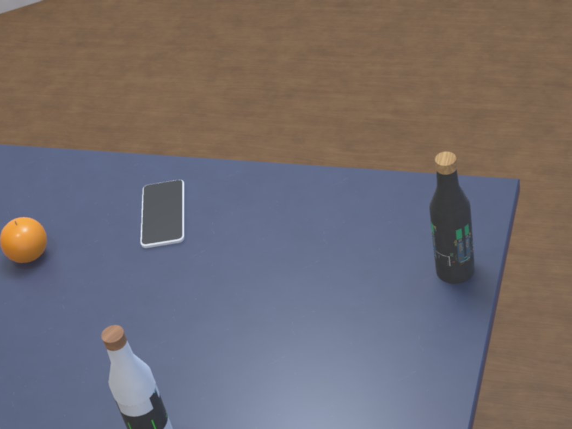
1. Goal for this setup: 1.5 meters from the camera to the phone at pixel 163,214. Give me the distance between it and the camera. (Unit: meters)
Approx. 2.03 meters
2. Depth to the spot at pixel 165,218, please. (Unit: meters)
Approx. 2.02 meters
